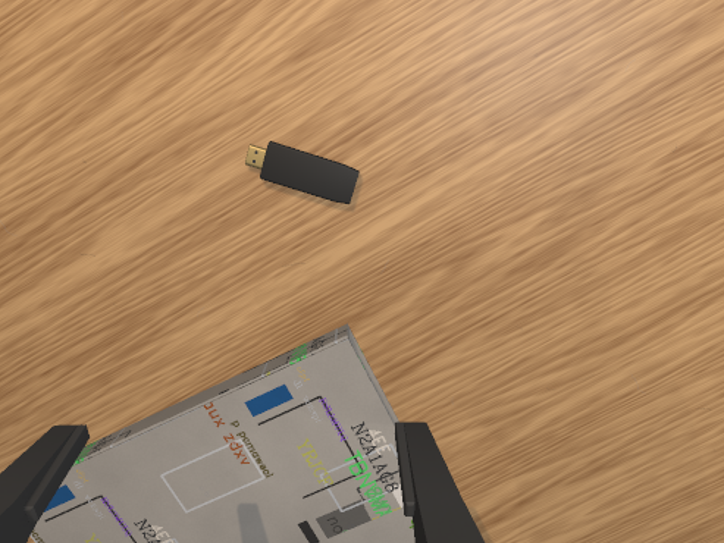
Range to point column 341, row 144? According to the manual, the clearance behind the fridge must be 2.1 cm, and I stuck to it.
I'd say 19.7 cm.
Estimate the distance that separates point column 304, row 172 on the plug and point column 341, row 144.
It comes to 1.9 cm.
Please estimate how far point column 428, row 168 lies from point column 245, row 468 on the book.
About 15 cm apart.
